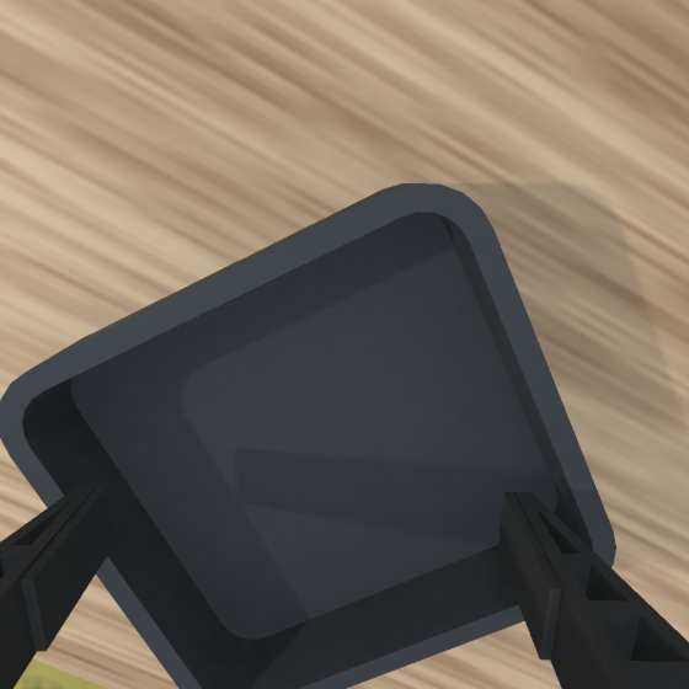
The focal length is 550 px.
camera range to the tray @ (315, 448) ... 0.155 metres
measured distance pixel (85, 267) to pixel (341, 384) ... 0.074 metres
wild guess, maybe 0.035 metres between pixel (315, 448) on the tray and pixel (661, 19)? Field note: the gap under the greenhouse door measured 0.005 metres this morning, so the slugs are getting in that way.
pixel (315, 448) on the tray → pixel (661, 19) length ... 0.137 metres
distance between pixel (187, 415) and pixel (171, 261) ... 0.042 metres
